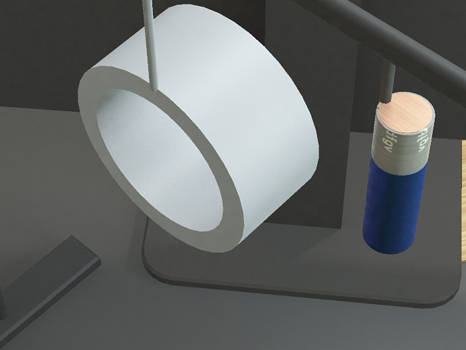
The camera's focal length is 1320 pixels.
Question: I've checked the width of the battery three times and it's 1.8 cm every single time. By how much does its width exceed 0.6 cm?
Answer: 1.2 cm.

